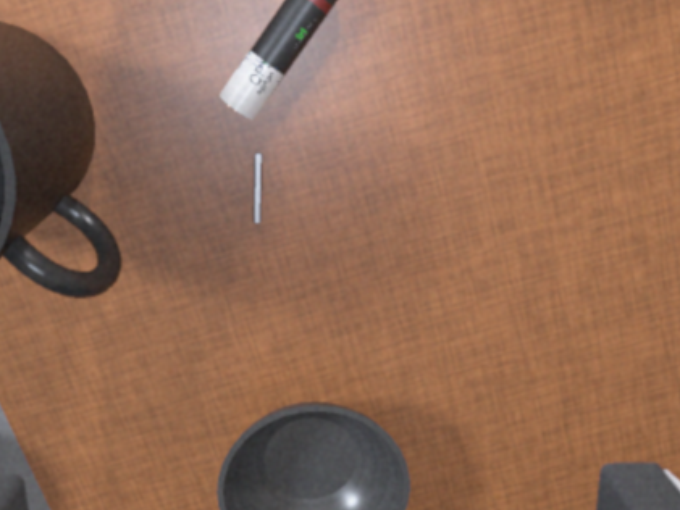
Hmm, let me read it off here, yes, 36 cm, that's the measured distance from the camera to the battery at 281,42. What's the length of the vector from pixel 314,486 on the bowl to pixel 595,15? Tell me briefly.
Straight line: 30.8 cm.

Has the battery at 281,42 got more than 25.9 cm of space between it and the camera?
Yes.

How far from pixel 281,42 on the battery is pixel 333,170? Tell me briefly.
Straight line: 7.5 cm.

